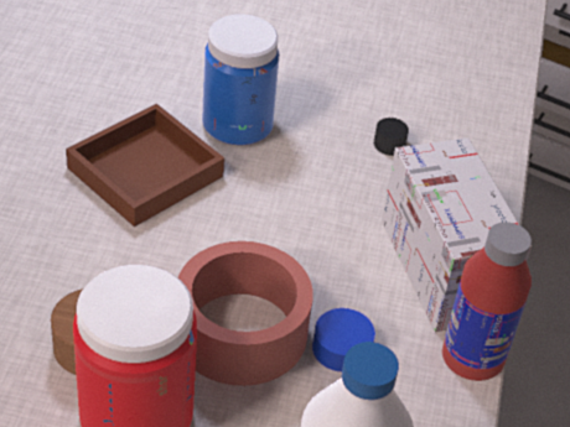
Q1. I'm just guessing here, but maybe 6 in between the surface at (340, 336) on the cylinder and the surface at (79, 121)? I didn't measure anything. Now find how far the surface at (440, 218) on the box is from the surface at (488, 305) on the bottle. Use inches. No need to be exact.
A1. Approx. 3 in

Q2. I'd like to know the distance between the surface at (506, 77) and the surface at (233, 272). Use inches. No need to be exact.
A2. Approx. 15 in

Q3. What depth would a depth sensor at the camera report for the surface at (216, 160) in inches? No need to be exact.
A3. Approx. 40 in

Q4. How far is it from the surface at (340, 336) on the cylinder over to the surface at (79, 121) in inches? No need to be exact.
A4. Approx. 13 in

